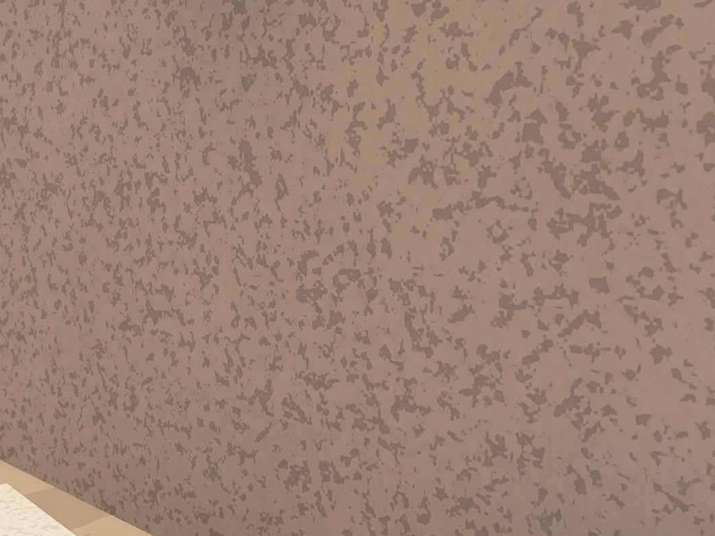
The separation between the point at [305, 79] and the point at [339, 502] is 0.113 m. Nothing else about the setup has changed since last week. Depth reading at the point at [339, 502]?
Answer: 0.243 m
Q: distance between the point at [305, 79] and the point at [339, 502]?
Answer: 0.113 m
